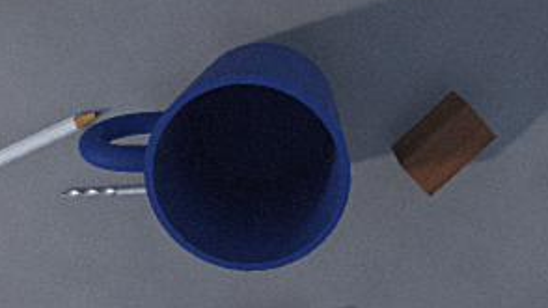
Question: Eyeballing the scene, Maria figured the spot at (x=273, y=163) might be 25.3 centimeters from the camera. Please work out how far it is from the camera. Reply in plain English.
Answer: Its depth is about 28.3 centimeters.

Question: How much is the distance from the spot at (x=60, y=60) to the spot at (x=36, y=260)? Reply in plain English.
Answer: 11.5 centimeters

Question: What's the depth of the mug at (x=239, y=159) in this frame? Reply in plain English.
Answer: 28.3 centimeters from the camera.

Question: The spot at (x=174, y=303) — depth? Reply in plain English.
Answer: I'd estimate 31.3 centimeters.

